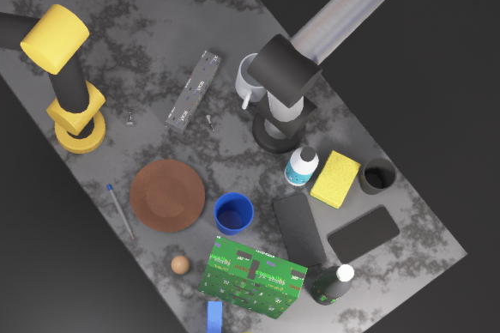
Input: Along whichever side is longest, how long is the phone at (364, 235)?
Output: 0.15 m
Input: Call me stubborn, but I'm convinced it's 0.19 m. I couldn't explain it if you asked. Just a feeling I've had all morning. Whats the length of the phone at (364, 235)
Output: 0.15 m
